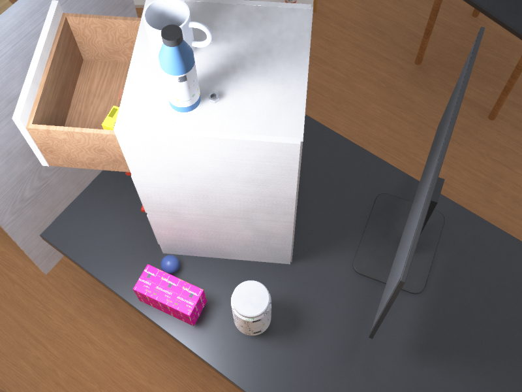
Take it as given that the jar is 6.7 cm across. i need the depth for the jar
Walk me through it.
Physical span ≈ 6.7 cm, as given
Edges: (231, 308), (271, 308)
Span in pixels = 271 − 231 = 40 px
Focal length ≈ 620 px
Distance from the camera = focal length × physical span / span in pixels = 620 × 6.7 / 40 = 103.8 cm
